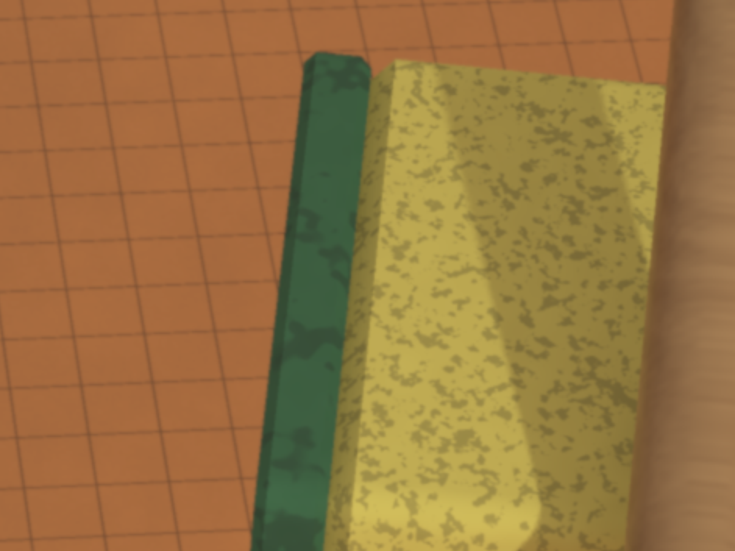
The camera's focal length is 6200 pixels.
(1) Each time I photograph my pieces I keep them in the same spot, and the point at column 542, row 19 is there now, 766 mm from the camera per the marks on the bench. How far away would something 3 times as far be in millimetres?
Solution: Going by the figure you gave, it's 2298 millimetres.
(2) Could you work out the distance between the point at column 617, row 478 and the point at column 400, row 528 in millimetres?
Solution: It comes to 15 millimetres.
